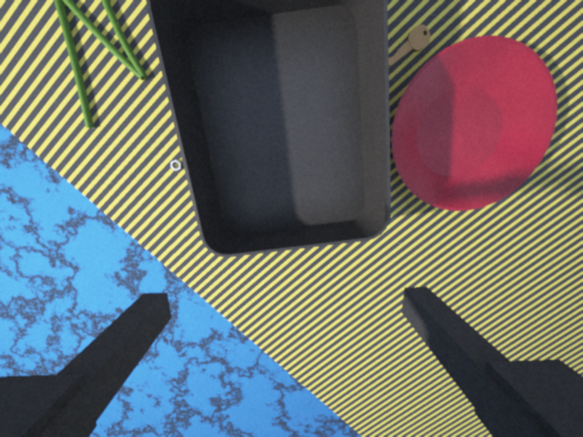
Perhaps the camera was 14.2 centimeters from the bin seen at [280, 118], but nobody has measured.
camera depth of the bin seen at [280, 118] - 22.6 centimeters
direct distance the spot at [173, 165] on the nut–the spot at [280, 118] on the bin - 12.1 centimeters
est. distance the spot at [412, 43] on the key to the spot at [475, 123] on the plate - 10.1 centimeters
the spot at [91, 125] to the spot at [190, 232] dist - 14.2 centimeters
